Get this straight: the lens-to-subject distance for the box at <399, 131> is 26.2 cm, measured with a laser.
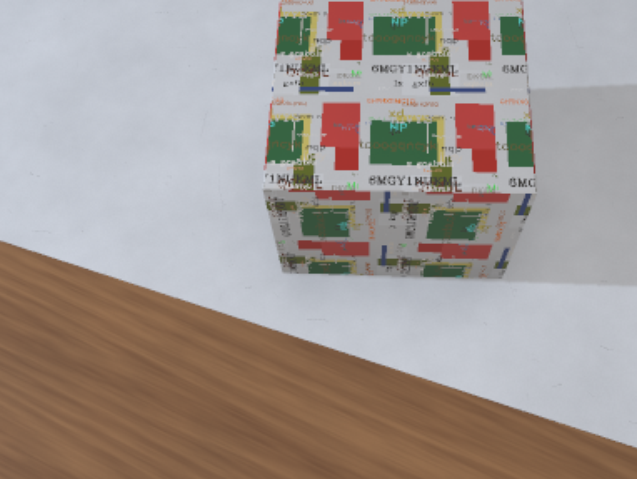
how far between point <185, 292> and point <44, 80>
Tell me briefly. I get 13.4 cm.
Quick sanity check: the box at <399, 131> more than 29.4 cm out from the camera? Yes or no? no
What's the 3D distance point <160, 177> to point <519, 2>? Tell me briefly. Straight line: 16.4 cm.
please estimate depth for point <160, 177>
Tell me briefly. That's 34.2 cm.
